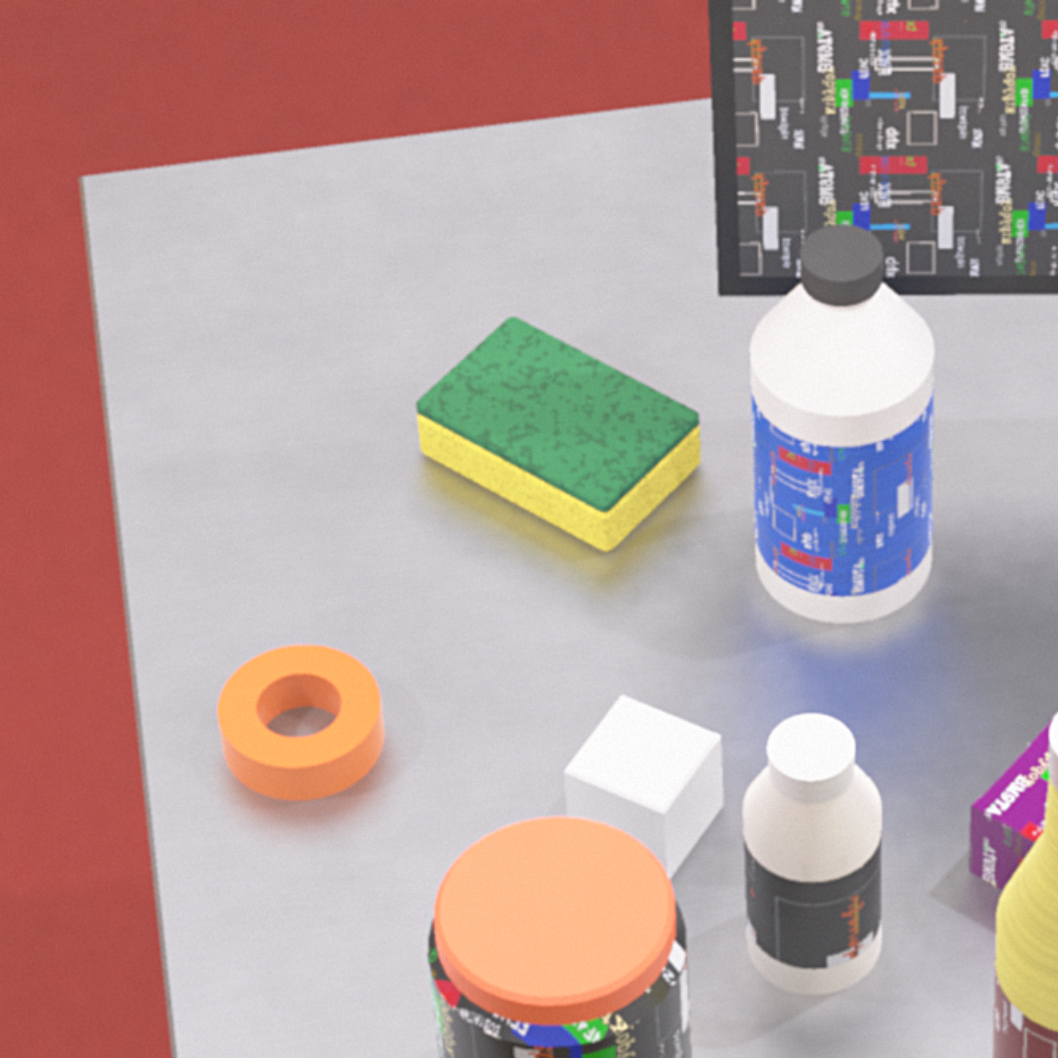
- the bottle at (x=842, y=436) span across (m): 0.07
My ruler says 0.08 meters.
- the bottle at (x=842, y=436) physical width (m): 0.08
